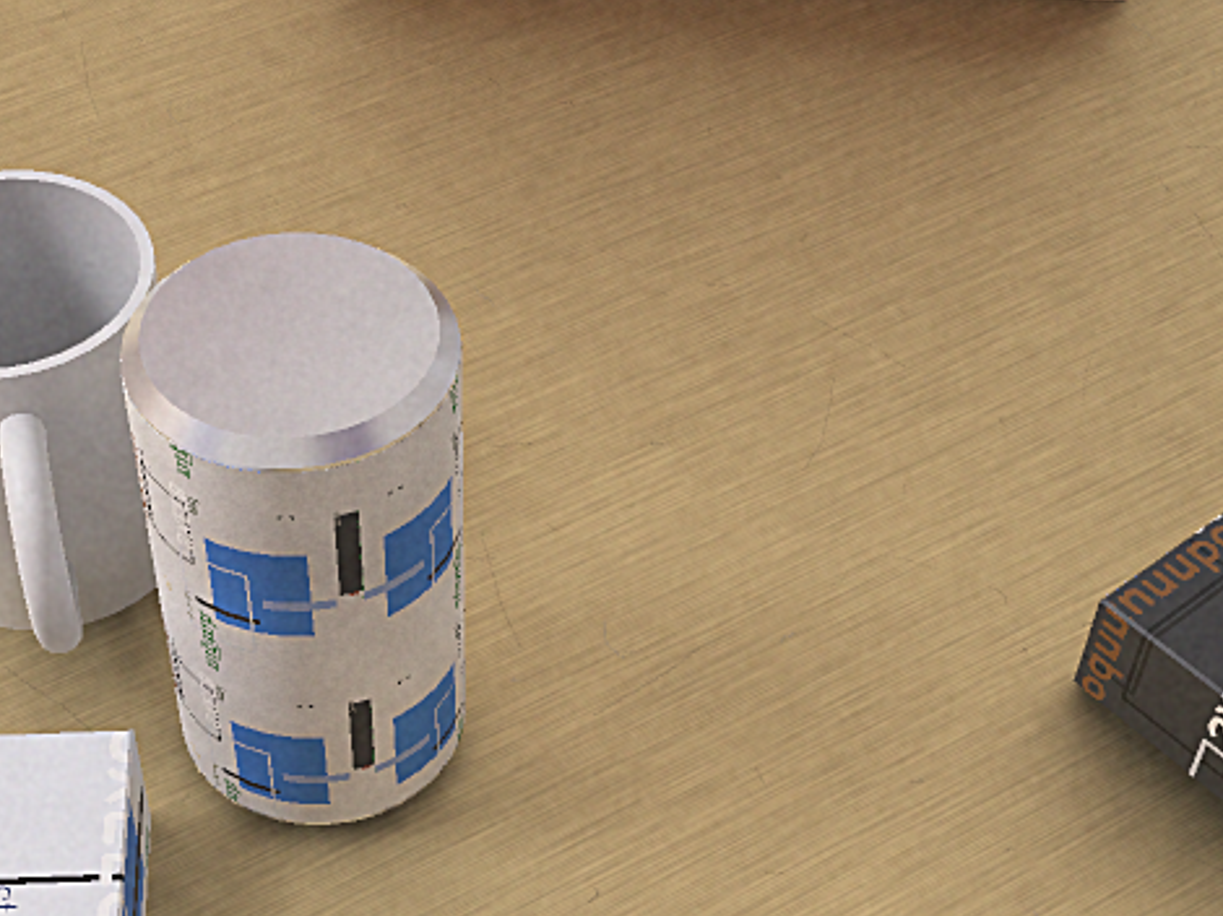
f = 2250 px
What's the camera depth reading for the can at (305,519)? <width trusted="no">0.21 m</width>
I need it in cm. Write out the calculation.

True size ≈ 6.3 cm
Edges: (149, 537), (460, 519)
Size in pixels = √((460 − 149)² + (537 − 519)²) = 312 px
Distance = focal length × true size / size in pixels = 2250 × 6.3 / 312 = 45.4 cm
